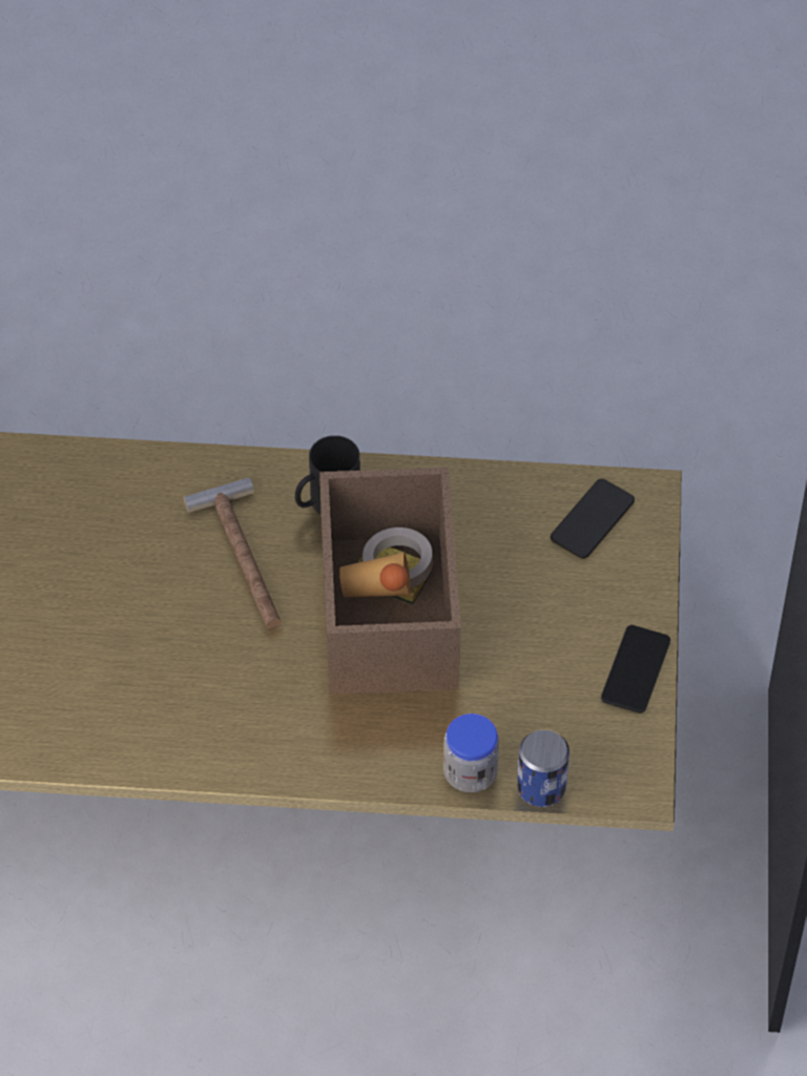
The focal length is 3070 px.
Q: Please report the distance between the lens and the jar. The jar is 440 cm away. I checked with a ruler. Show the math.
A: Distance from the camera = 440.0 cm (given)
No estimate is needed, so the answer is 440.0 cm.
